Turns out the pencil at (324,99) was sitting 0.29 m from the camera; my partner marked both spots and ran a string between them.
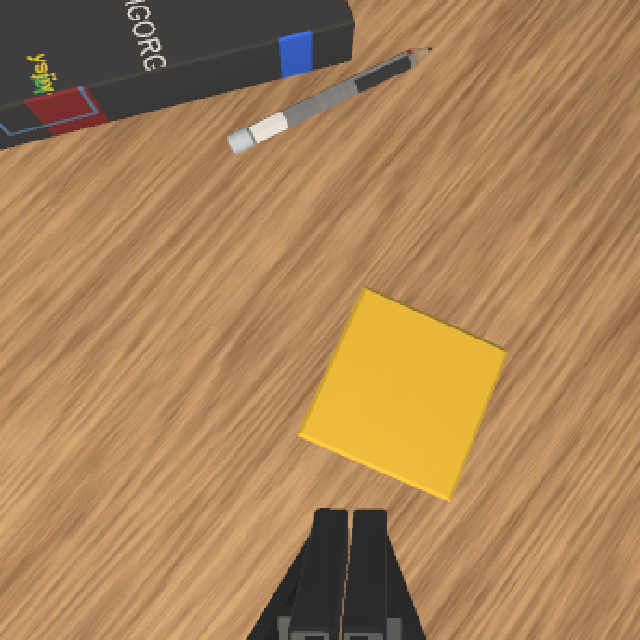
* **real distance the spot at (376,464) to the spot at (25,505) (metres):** 0.156
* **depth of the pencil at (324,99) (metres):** 0.29
